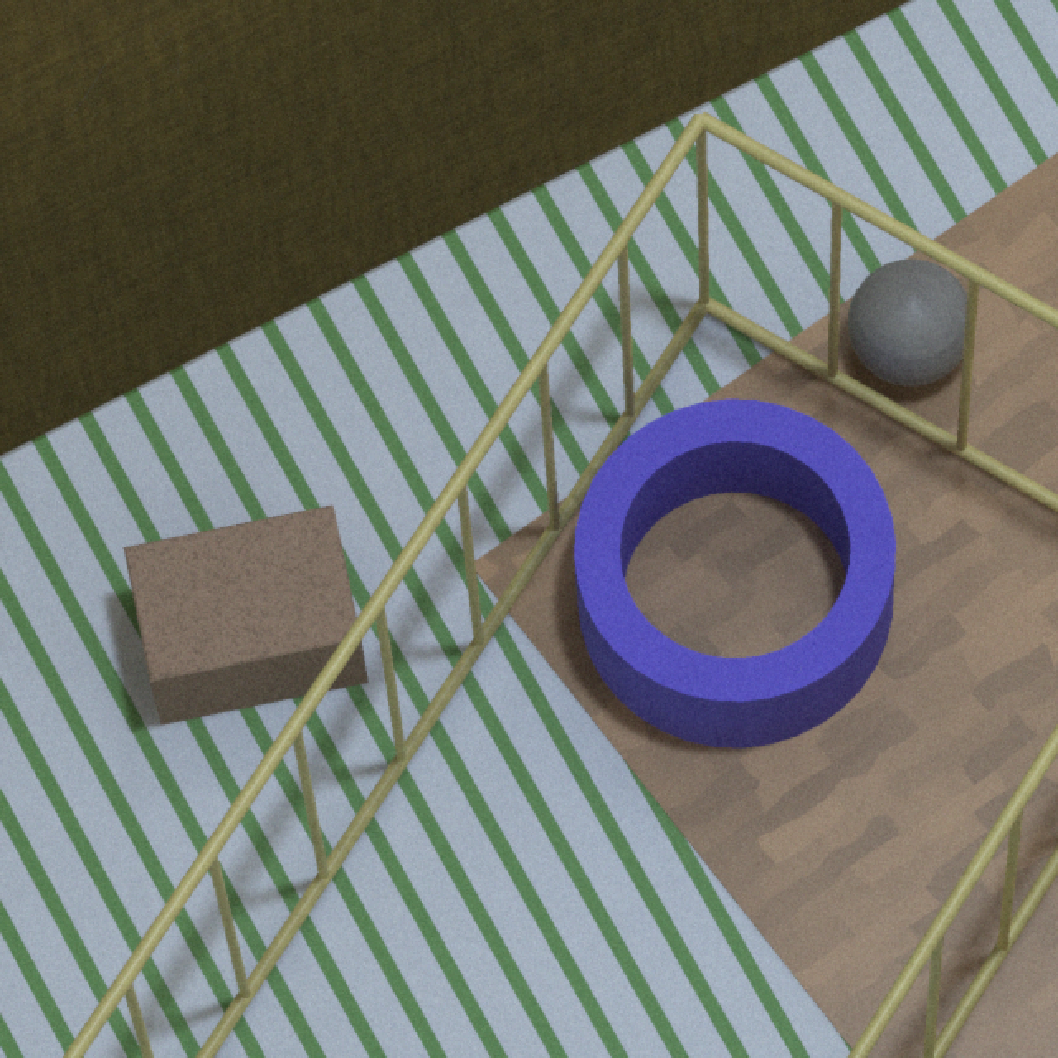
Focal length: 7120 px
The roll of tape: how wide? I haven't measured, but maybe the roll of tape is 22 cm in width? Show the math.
Depth ≈ 233.9 cm
Opposite edges: (576, 573), (893, 573)
Span in the image = 893 - 576 = 317 px
True span = depth × span in the image / focal length = 233.9 × 317 / 7120 = 10.4 cm
